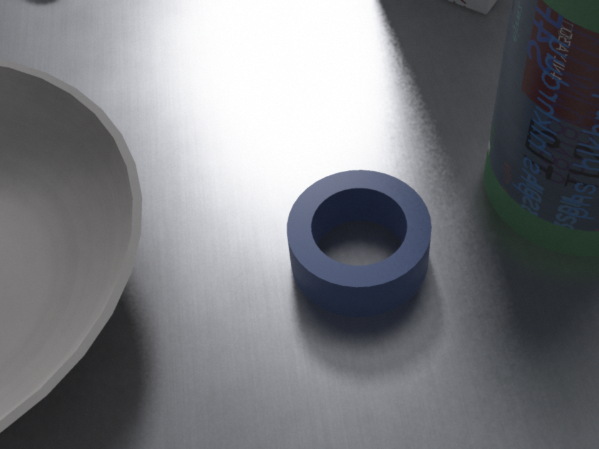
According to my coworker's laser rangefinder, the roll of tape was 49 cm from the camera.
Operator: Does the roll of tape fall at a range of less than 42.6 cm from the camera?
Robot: No
